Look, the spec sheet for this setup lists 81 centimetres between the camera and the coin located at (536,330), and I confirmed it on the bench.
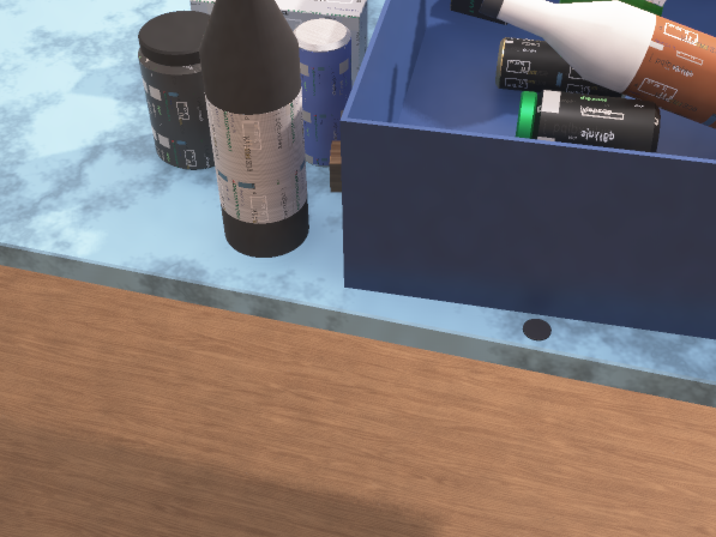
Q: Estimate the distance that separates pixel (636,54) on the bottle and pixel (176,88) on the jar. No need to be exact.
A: 44 centimetres
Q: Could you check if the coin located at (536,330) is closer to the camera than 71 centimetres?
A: no
